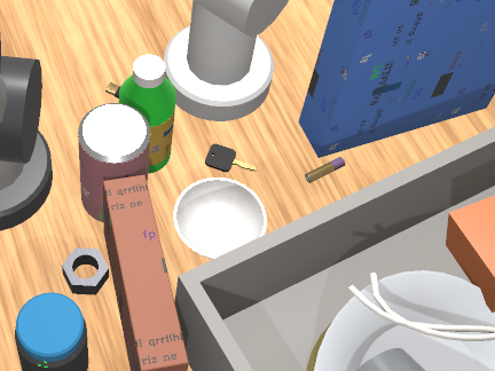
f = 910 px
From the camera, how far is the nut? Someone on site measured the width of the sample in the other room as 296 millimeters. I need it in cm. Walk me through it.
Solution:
True size ~ 4.3 cm
Opposite edges: (62, 270), (107, 272)
Size in the image = sqrt((107 - 62)**2 + (272 - 270)**2) = 45 px
Depth = focal length * true size / size in the image = 910 * 4.3 / 45 = 87.0 cm
